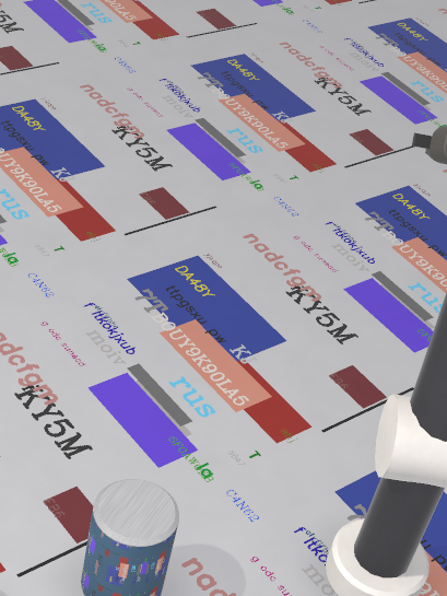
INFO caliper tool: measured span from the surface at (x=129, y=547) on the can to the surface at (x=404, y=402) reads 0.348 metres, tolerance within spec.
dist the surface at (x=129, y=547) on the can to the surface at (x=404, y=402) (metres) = 0.348
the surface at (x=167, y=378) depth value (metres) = 1.751
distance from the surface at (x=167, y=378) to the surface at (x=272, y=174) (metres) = 0.601
